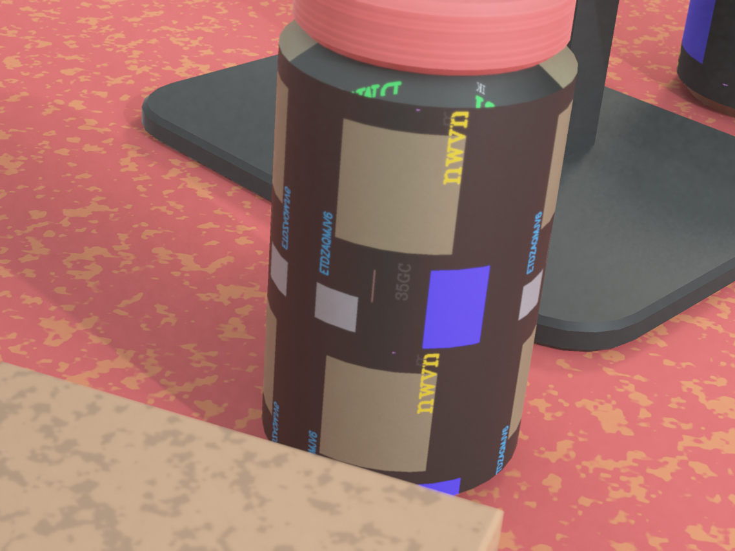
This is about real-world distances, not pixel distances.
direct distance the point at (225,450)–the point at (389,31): 3.9 inches
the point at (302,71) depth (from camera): 11 inches
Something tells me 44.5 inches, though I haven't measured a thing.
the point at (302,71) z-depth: 11 inches
